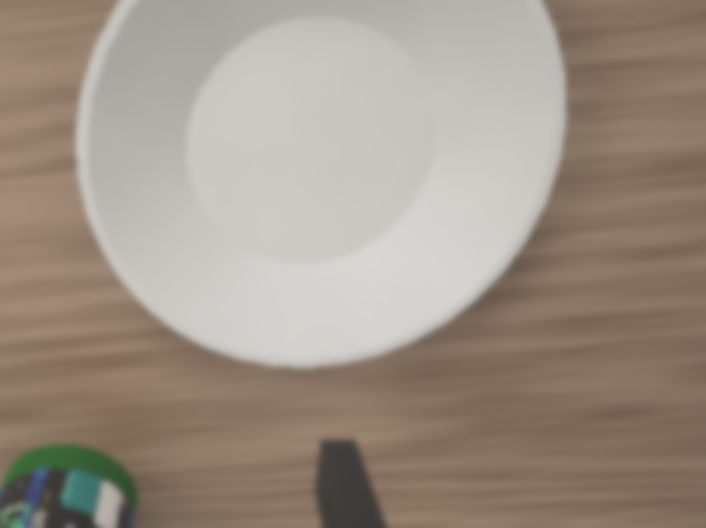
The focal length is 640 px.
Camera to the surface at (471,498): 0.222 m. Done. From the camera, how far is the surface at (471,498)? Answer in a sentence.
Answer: I'll go with the given 0.222 m.
